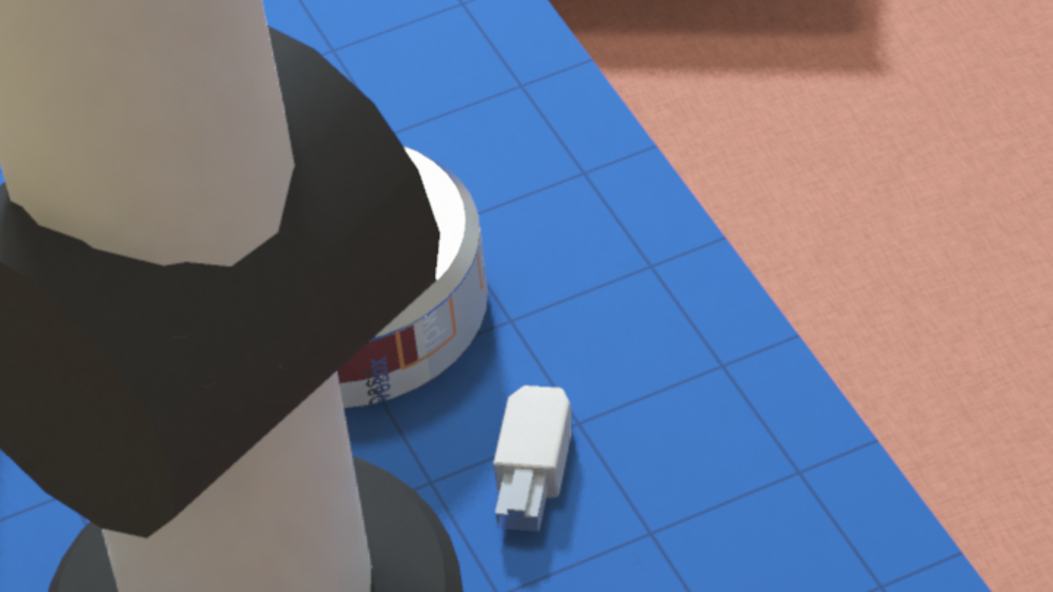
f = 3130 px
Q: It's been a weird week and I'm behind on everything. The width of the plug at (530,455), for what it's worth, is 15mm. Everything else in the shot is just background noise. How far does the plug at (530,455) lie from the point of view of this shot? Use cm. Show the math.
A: True size ≈ 1.5 cm (as stated)
Opposite edges: (497, 452), (565, 465)
Size in the image = sqrt((565 - 497)^2 + (465 - 452)^2) = 69 px
Depth = focal length * true size / size in the image = 3130 * 1.5 / 69 = 68.0 cm
